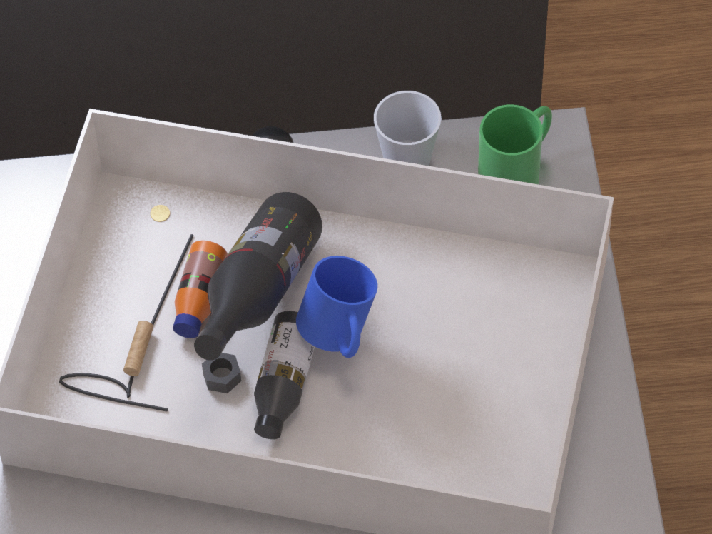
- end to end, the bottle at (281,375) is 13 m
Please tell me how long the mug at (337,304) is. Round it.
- around 10 cm
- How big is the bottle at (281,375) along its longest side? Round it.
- 13 m can't be right. It looks like about 13 cm.
